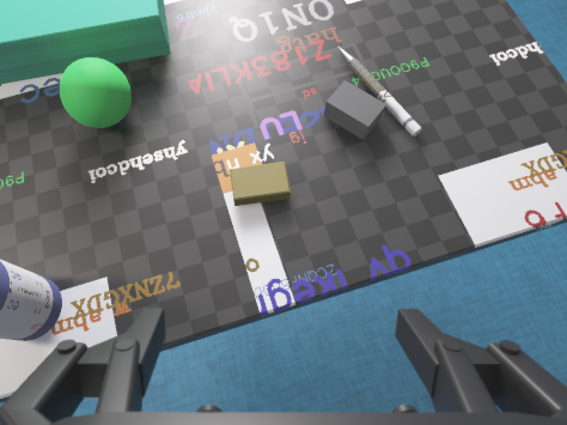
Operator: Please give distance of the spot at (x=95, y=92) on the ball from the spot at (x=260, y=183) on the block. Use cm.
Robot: About 15.7 centimeters apart.
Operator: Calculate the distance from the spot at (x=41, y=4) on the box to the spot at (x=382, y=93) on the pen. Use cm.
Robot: It's about 33 centimeters.
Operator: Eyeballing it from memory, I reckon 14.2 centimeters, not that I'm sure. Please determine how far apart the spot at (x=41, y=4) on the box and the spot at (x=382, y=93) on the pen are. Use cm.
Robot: ~33 centimeters
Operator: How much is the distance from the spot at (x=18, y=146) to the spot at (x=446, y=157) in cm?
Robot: Somewhere around 39.5 centimeters.
